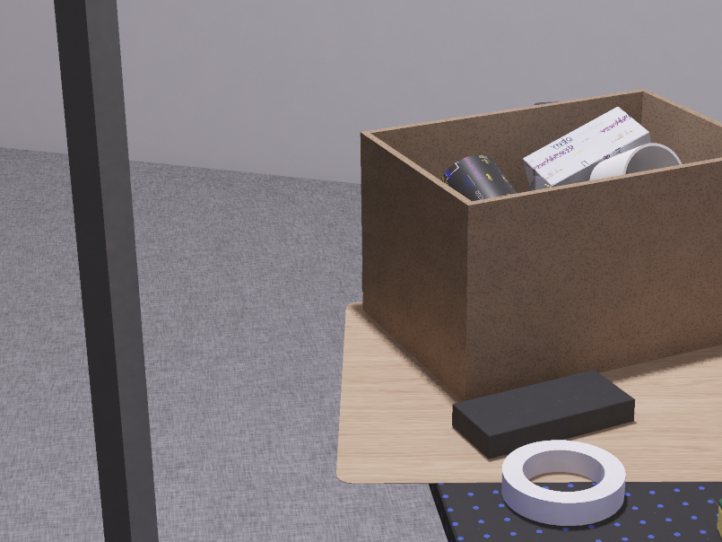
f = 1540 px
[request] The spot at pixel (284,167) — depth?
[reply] 4.94 m.
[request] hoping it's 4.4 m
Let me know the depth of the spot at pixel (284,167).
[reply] 4.94 m.
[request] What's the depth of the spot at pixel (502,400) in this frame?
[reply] 1.55 m.
